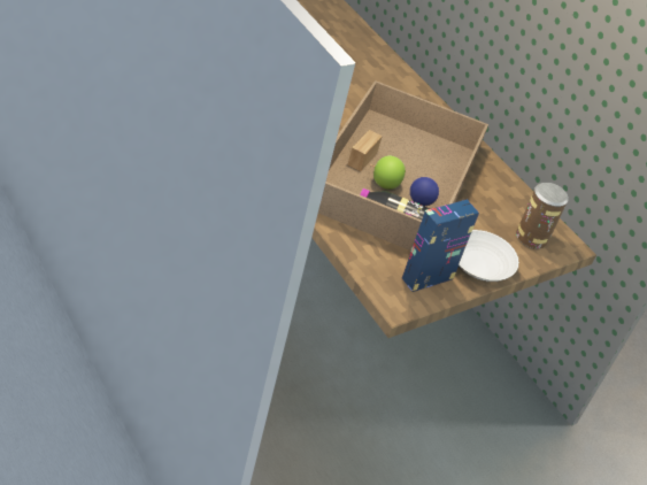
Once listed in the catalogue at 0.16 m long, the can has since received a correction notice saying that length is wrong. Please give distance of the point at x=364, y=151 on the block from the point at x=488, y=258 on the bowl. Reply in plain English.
About 0.33 m.
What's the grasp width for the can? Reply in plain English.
Around 0.06 m across.
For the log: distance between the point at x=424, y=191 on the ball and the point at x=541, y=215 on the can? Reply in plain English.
Somewhere around 0.23 m.
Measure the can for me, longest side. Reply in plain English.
About 0.13 m, I think.
